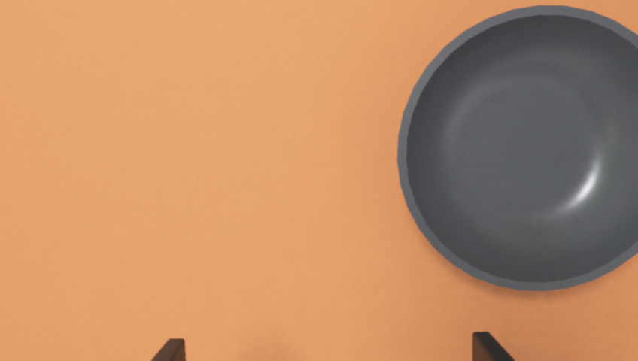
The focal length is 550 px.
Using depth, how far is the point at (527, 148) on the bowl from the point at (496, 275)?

4.9 cm

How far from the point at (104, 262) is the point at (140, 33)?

8.9 cm

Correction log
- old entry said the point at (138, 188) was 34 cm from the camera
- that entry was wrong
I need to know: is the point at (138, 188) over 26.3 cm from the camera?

no

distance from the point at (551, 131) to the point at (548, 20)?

4.1 cm

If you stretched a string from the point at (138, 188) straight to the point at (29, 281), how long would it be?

5.9 cm

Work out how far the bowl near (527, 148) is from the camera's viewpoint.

19.8 cm

